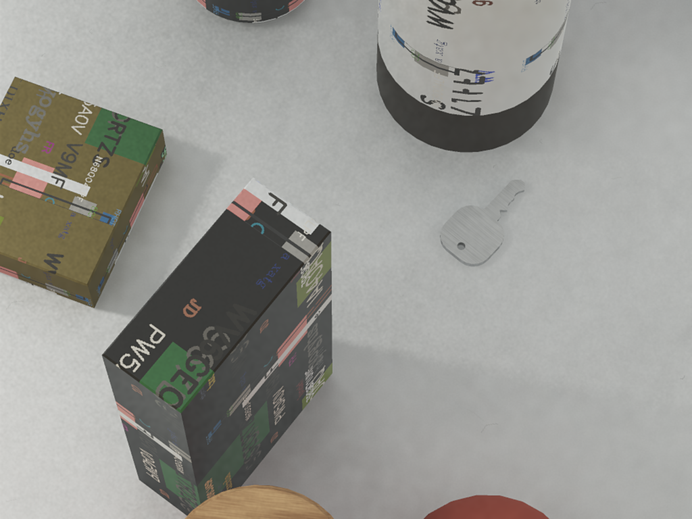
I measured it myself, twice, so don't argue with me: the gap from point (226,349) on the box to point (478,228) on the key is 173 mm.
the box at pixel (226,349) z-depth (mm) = 604
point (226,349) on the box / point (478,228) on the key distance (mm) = 173
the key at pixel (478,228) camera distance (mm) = 752
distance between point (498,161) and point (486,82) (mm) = 56
